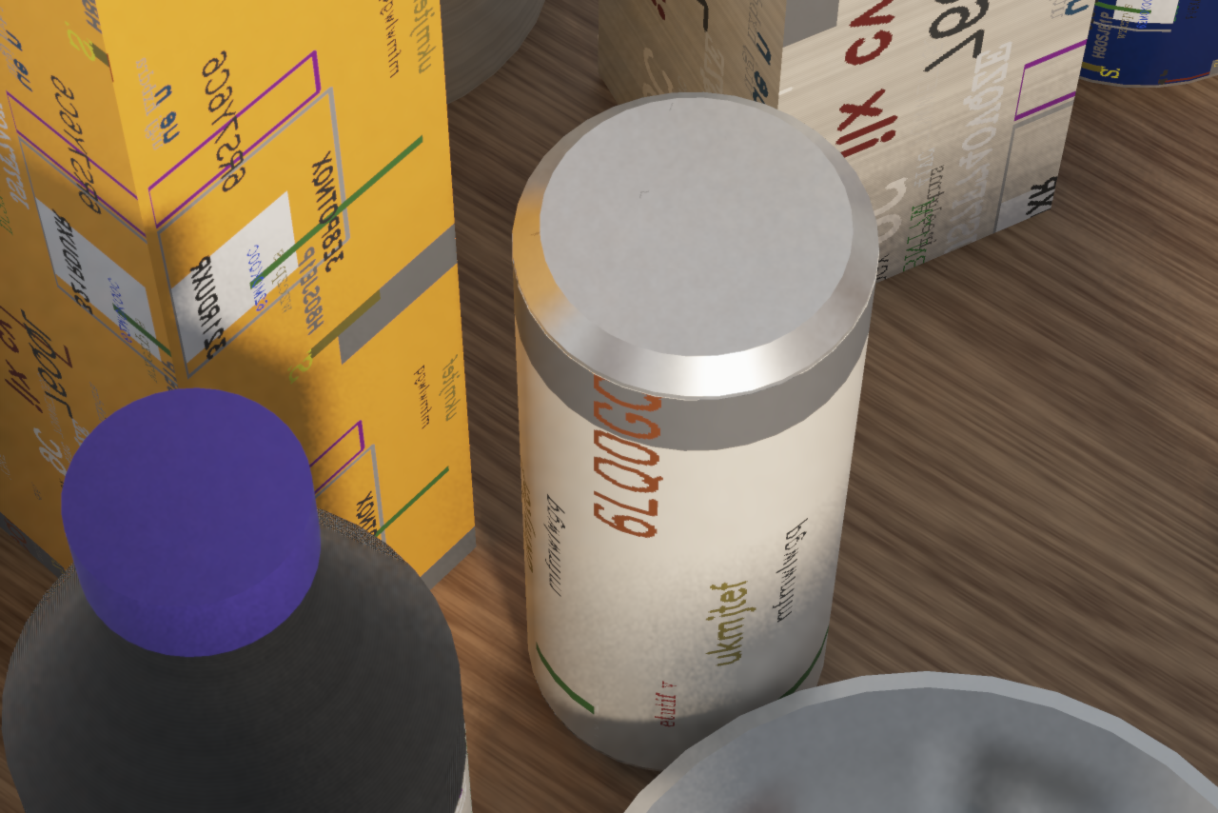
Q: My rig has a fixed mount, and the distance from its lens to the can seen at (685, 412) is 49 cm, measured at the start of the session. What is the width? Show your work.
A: Depth = 49.0 cm, as given
Edges: (519, 438), (856, 424)
Size in the image = sqrt((856 - 519)^2 + (438 - 424)^2) = 337 px
Focal length: about 3200 px
True size = depth * size in the image / focal length = 49.0 * 337 / 3200 = 5.2 cm
